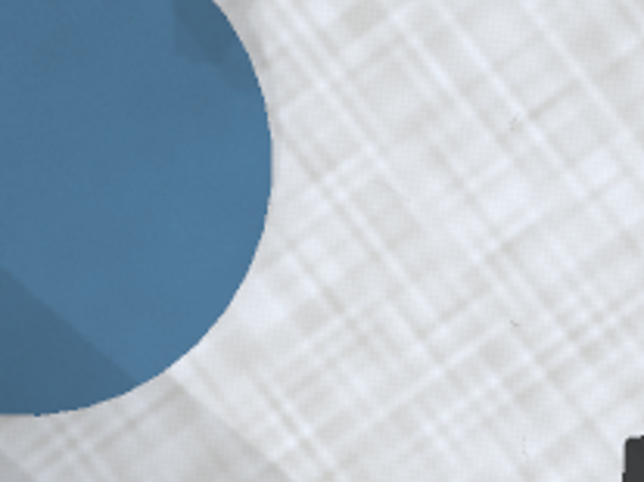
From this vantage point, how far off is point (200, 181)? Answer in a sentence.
The camera sees point (200, 181) at a depth of 0.18 m.
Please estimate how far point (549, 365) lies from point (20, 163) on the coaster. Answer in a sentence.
Taking depth into account, point (20, 163) on the coaster and point (549, 365) are 0.101 m apart.
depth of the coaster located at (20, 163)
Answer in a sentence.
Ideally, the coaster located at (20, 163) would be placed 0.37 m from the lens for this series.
Along the camera's viewing axis, the coaster located at (20, 163) is 0.177 m out.
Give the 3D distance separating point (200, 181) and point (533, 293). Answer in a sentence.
In the real scene, point (200, 181) and point (533, 293) are separated by 0.062 m, point to point.
